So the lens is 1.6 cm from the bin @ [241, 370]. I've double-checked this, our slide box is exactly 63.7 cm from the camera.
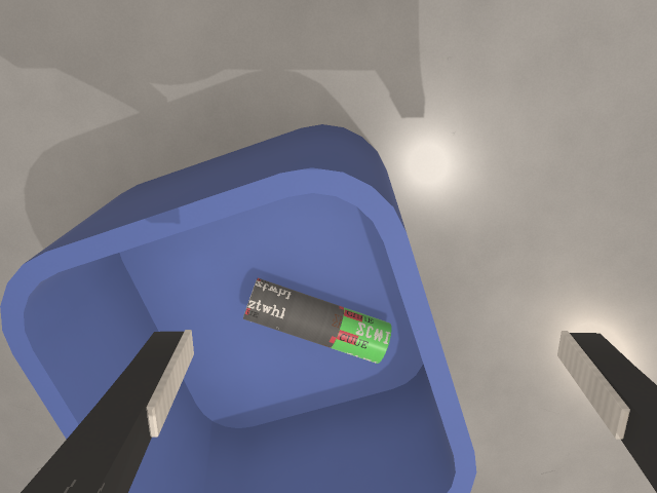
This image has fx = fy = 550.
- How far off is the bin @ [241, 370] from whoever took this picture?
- 1.6 cm can't be right. It looks like about 29.3 cm.
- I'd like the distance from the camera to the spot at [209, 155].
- About 25.4 cm.
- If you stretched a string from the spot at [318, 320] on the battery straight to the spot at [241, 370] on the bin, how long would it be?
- About 6.2 cm.
